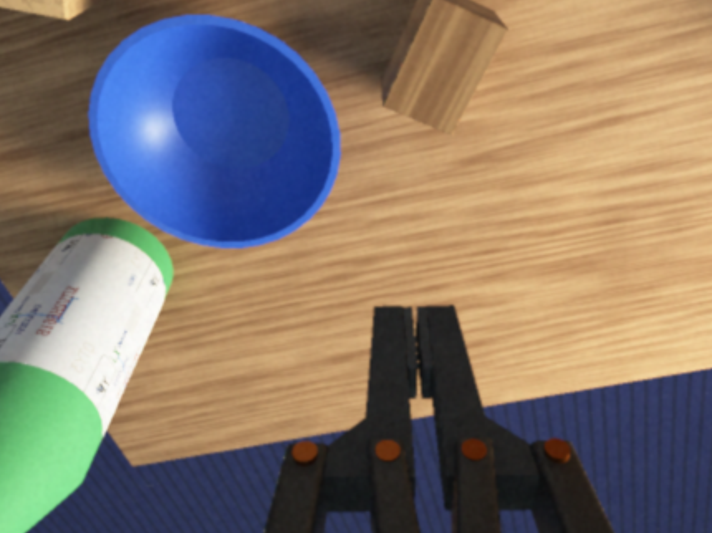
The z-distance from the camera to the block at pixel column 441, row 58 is 214 mm.
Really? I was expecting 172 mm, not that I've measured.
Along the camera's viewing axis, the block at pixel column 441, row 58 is 214 mm out.
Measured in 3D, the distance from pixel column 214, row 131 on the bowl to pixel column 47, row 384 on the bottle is 117 mm.
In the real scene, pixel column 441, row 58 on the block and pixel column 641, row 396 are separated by 1678 mm, point to point.
